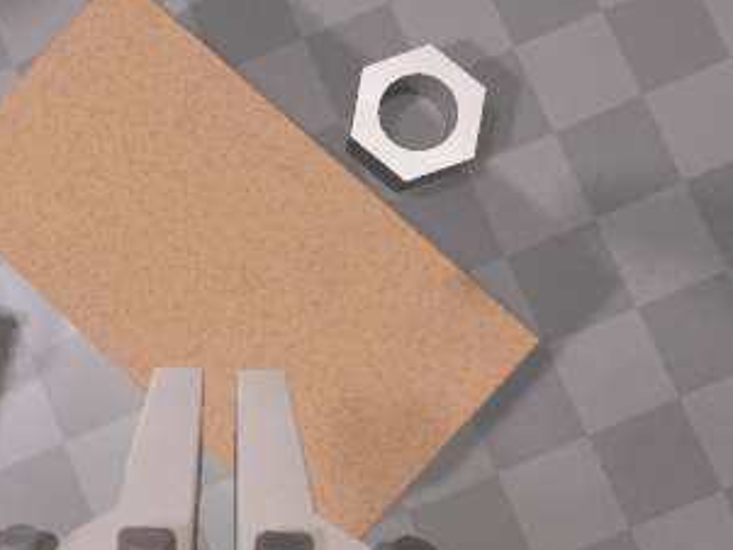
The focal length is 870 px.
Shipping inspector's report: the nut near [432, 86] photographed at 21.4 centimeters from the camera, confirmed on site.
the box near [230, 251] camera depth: 17.7 centimeters
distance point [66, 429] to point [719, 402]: 15.7 centimeters
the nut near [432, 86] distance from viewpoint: 21.4 centimeters
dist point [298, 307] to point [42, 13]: 10.8 centimeters
